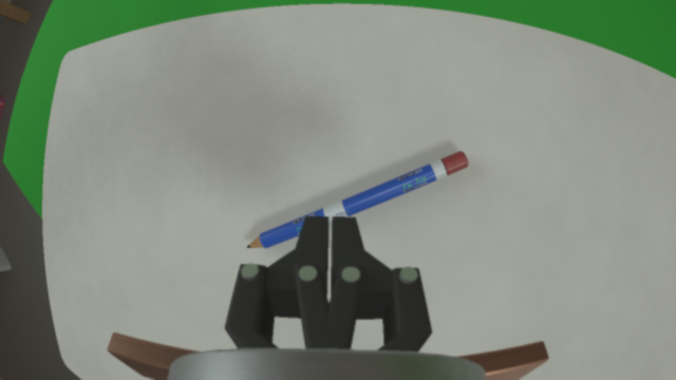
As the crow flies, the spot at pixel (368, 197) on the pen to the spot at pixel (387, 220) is 2 cm.
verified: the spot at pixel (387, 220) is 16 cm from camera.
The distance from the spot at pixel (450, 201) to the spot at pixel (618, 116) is 13 cm.
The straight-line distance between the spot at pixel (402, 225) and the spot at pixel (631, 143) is 16 cm.
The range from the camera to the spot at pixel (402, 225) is 16 cm.
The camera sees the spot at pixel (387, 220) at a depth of 16 cm.
